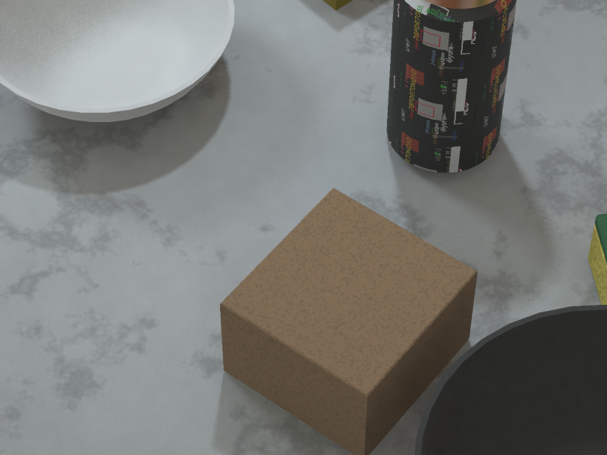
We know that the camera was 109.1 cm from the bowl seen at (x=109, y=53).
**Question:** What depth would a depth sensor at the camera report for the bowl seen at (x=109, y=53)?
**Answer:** The camera is separated from the bowl seen at (x=109, y=53) by 109.1 cm.

